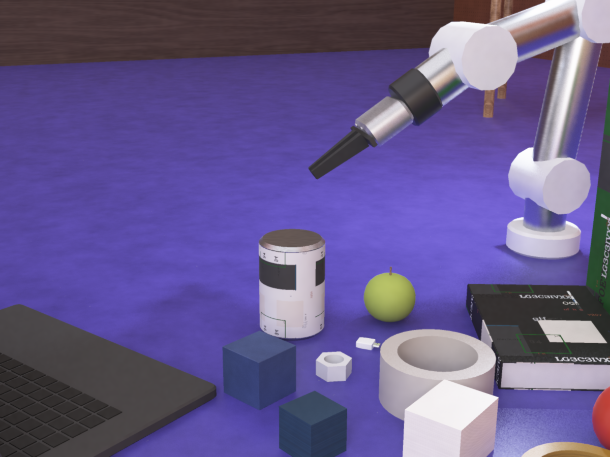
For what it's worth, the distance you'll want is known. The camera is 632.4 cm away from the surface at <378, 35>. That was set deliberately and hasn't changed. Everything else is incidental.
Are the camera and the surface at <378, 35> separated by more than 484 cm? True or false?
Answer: True.
